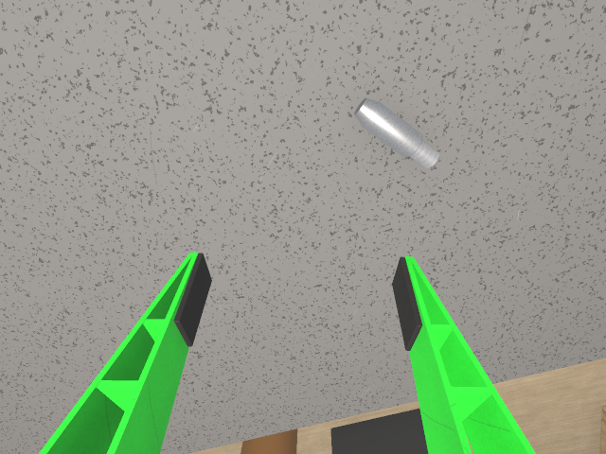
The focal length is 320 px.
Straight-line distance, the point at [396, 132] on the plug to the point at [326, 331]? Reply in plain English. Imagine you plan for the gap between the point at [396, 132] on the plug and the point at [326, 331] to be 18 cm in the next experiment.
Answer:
A straight line from the point at [396, 132] on the plug to the point at [326, 331] would be 13.6 cm long.
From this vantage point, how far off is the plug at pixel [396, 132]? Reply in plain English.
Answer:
The plug at pixel [396, 132] has a depth from the camera of 14.3 cm.
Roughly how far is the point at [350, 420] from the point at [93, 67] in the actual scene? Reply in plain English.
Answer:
Measured point to point, the point at [350, 420] and the point at [93, 67] are 160.6 cm apart.
